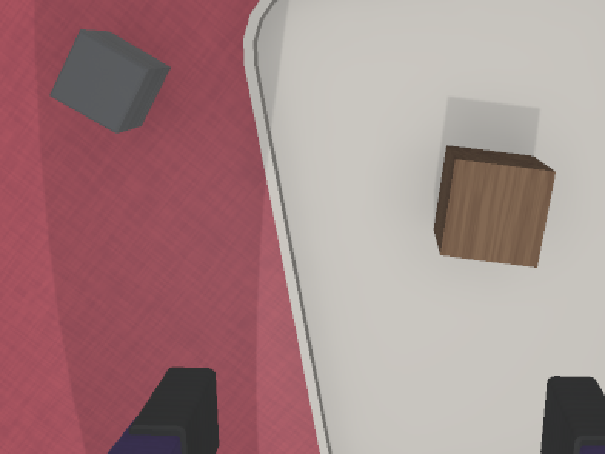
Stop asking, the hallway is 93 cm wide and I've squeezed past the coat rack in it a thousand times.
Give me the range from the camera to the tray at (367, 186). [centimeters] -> 32 cm
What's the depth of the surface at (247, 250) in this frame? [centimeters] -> 33.9 cm
